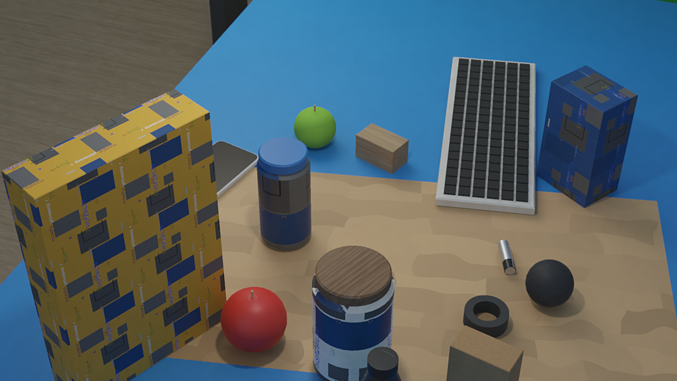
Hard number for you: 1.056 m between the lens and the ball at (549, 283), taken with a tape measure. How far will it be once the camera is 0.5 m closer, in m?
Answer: 0.556 m
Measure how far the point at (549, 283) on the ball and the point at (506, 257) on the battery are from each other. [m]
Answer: 0.083 m
